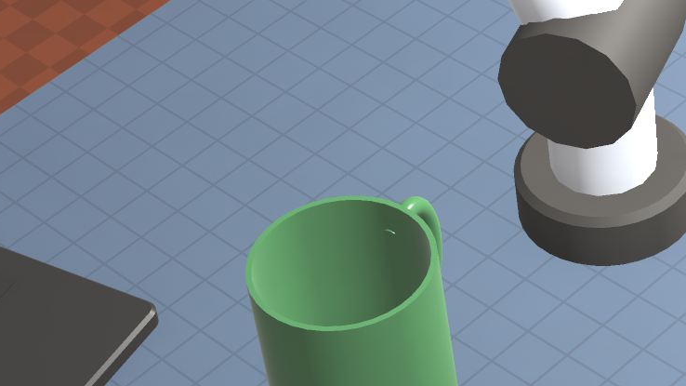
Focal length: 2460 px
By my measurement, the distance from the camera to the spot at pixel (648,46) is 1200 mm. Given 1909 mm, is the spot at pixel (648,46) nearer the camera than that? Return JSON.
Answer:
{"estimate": true}
